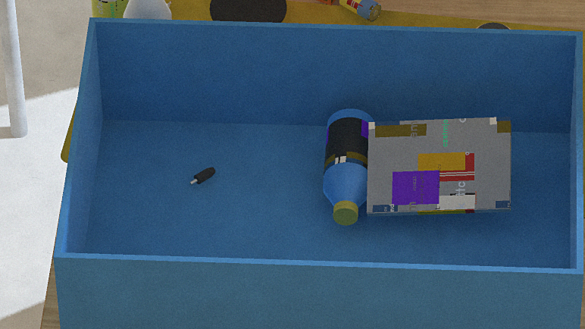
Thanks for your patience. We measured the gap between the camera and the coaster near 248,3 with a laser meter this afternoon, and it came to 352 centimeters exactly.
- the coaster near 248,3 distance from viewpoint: 352 centimeters.
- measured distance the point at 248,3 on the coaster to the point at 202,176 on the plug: 27 centimeters.
